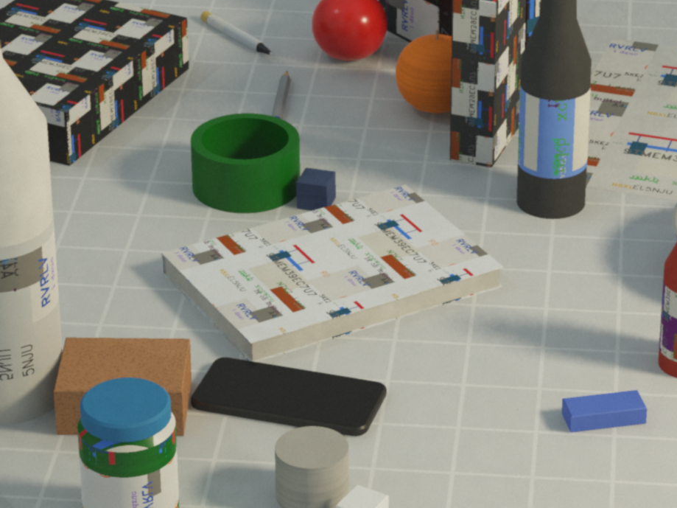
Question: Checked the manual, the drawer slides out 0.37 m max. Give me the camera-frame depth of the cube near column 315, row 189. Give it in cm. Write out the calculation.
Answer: Physical size ≈ 3.3 cm
Edges: (297, 189), (335, 189)
Size in pixels = 335 - 297 = 38 px
Focal length ≈ 2710 px
Depth = focal length × physical size / size in pixels = 2710 × 3.3 / 38 = 235.3 cm
